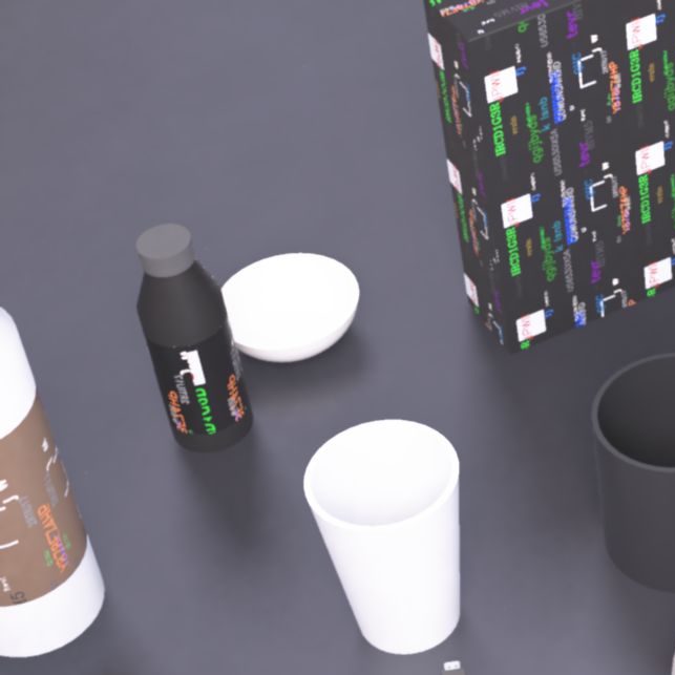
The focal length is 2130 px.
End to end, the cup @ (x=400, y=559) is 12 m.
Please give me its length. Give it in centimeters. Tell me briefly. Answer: About 12.1 cm, going by the photo. Is 12 m a typo?
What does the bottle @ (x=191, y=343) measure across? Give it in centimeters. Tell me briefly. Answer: Around 4.7 cm, I'd say.
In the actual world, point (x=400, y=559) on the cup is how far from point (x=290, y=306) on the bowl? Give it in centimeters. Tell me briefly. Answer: That's roughly 31.2 cm.
